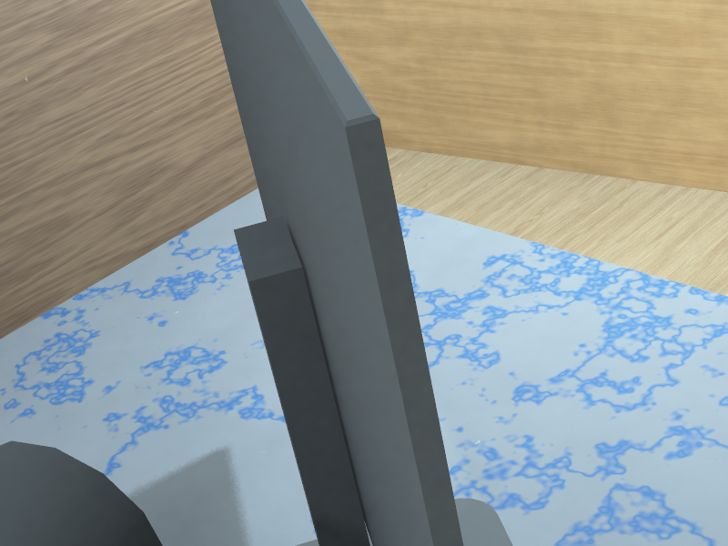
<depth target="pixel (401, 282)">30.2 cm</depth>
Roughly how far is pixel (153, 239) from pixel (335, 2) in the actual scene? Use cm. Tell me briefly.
Straight line: 189.8 cm.
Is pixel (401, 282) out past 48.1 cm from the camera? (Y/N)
N.
